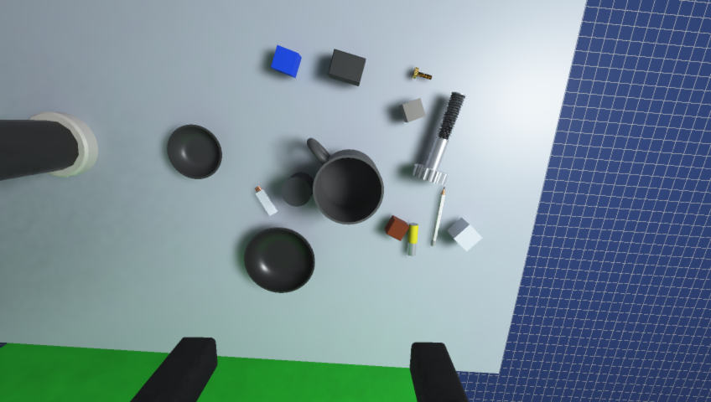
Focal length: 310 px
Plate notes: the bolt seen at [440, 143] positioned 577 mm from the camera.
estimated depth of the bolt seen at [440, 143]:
577 mm
